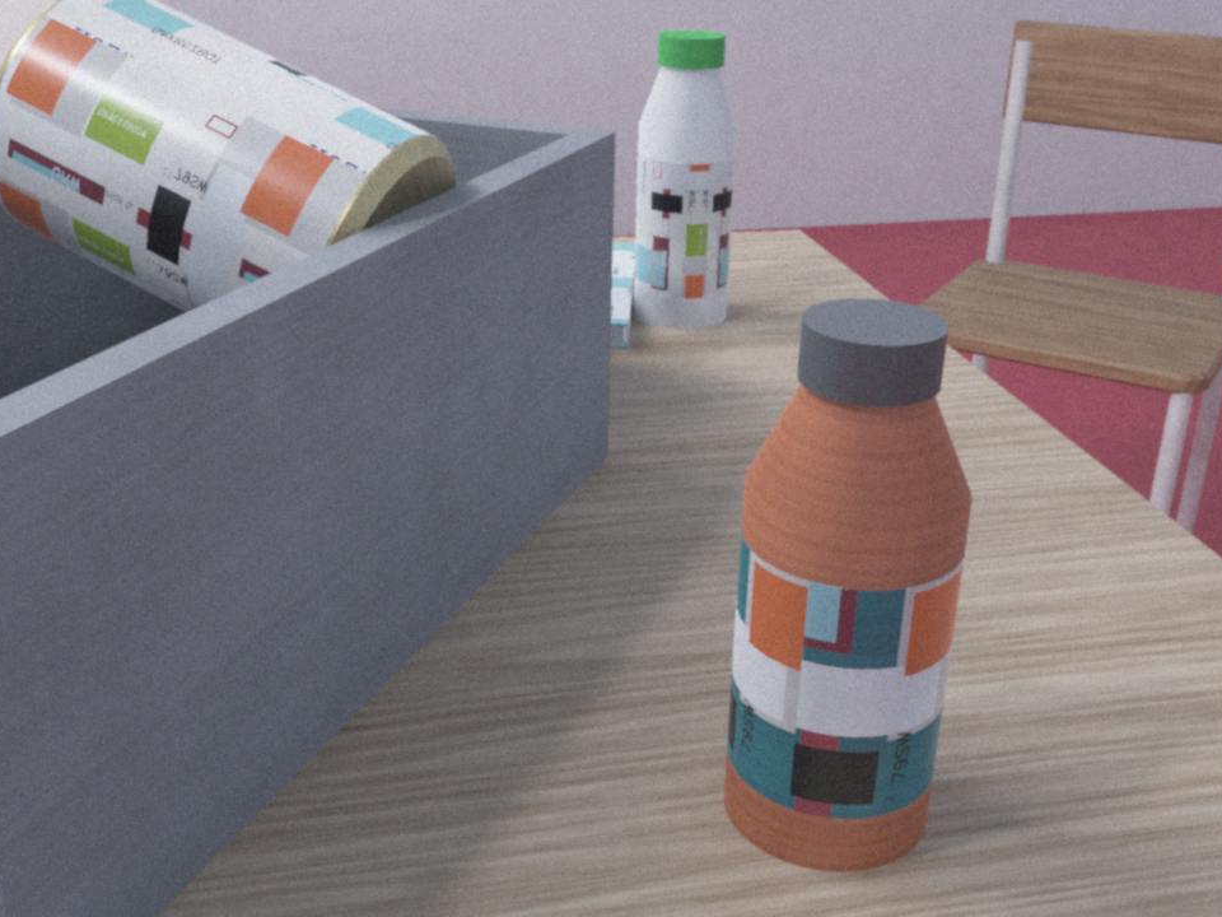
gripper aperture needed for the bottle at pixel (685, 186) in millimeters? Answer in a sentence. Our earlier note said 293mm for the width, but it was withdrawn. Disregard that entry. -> The width of the bottle at pixel (685, 186) is 43mm.
